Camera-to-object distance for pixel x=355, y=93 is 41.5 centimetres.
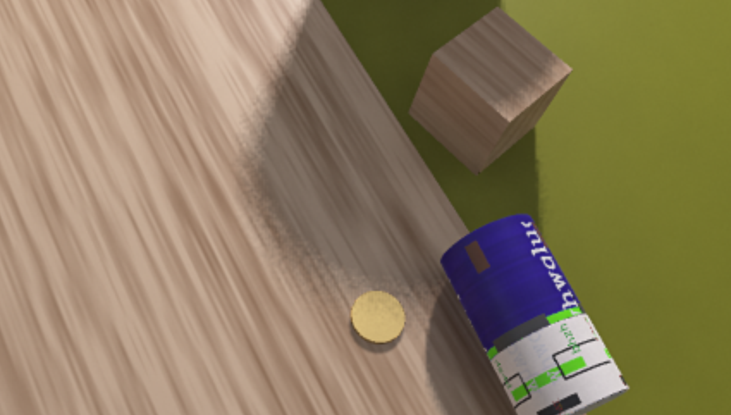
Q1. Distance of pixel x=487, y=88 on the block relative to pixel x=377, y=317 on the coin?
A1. 11.5 centimetres

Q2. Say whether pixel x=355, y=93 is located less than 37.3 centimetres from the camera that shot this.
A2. no

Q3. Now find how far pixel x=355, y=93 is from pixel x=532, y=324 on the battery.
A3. 15.5 centimetres

